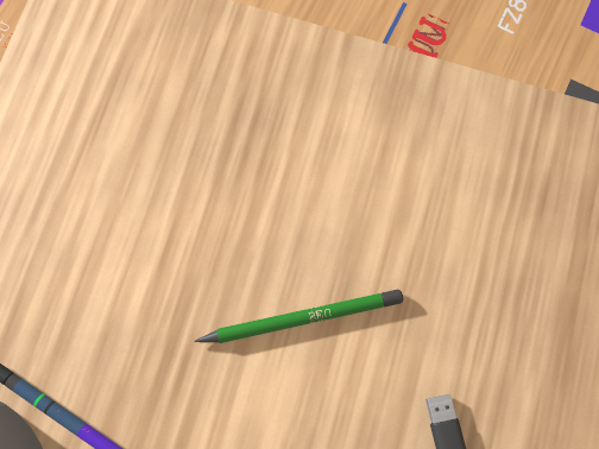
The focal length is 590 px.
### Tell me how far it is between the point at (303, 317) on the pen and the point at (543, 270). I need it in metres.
From the point at (303, 317) on the pen to the point at (543, 270) it is 0.133 meters.

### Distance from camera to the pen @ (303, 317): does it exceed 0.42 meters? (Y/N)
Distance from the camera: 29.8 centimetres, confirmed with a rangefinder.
N

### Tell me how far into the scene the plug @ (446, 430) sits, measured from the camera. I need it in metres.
The plug @ (446, 430) is at a depth of 0.288 meters.

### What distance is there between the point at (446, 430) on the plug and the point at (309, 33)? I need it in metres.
A straight line from the point at (446, 430) on the plug to the point at (309, 33) would be 0.23 meters long.

